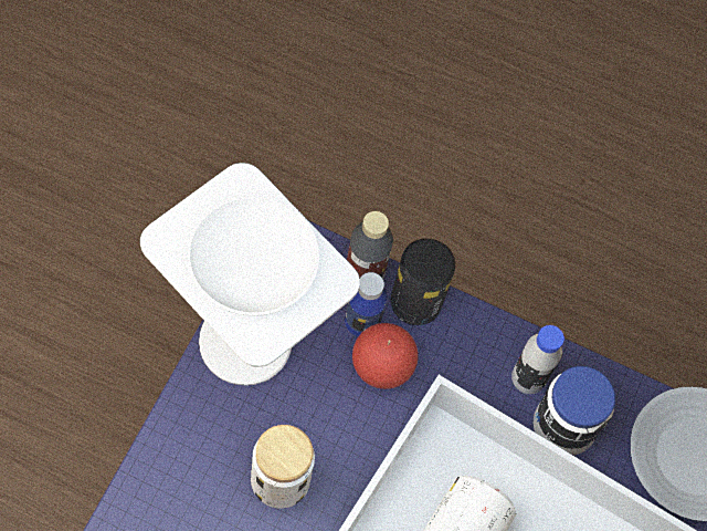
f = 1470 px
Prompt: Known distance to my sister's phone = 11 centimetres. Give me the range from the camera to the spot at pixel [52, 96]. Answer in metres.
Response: 2.8 m

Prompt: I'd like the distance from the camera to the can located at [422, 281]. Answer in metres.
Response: 1.74 m

